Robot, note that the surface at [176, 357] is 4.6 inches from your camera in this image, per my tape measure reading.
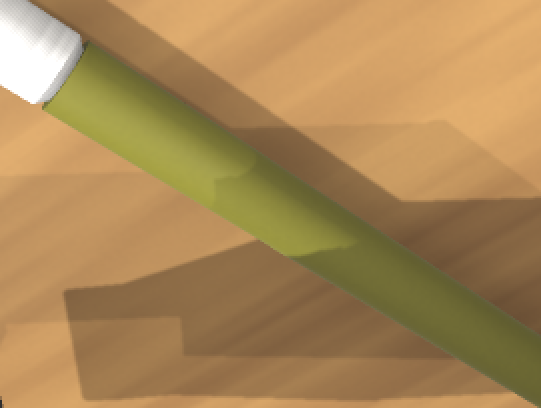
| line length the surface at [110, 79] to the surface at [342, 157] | 1.2 inches |
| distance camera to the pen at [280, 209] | 3.6 inches |
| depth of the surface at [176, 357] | 4.6 inches |
